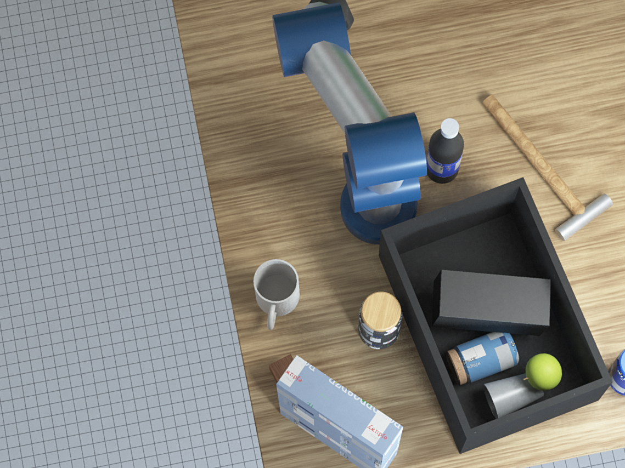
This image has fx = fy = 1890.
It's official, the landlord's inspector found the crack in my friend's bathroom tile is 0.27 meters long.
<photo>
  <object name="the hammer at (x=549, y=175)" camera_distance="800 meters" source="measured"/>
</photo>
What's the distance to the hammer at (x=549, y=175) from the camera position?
Roughly 3.36 meters. The 800 meters figure must have the wrong number or unit.
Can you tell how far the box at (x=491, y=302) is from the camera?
roughly 3.18 meters
